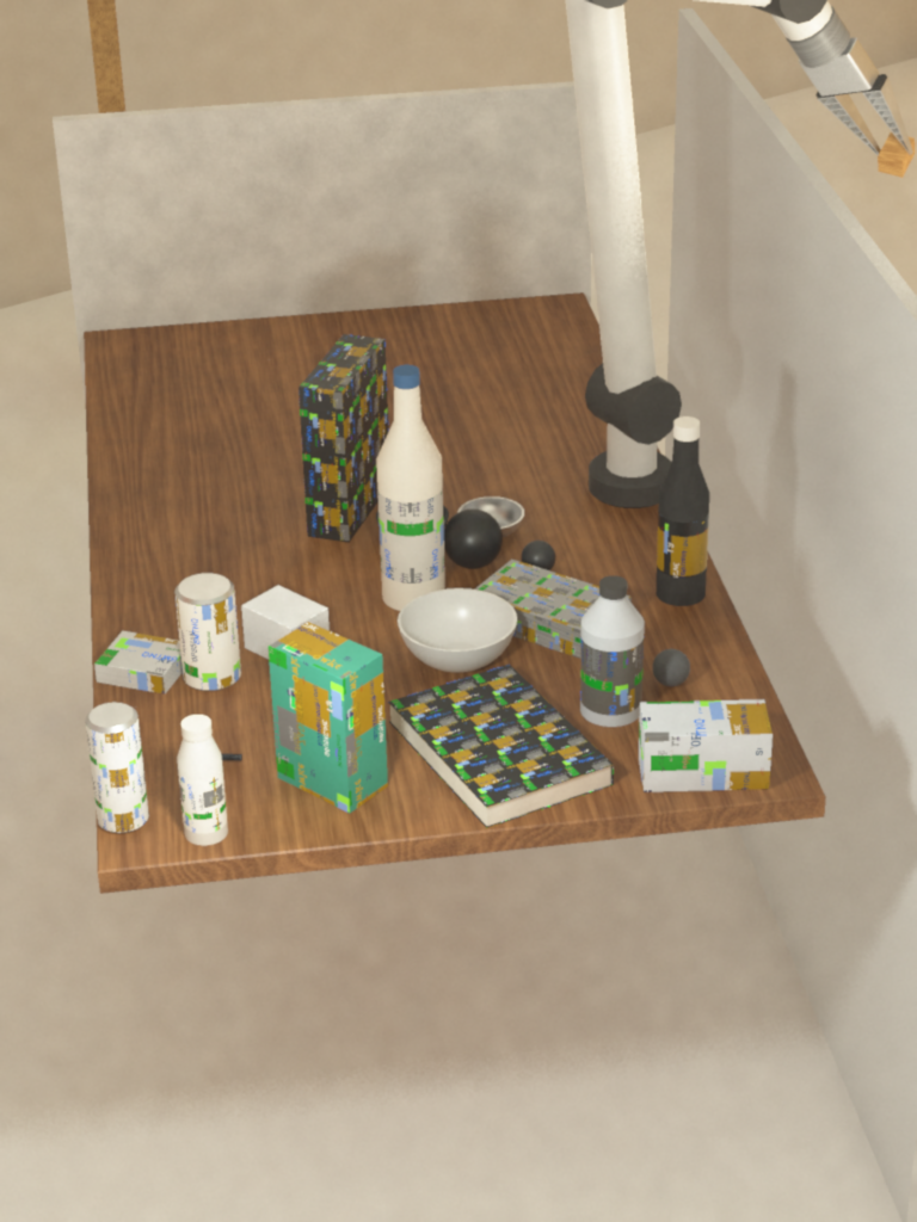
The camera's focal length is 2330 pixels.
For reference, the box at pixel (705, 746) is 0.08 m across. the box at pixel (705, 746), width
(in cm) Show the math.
Actual size = 8.0 cm (given)
Answer: 8.0 cm
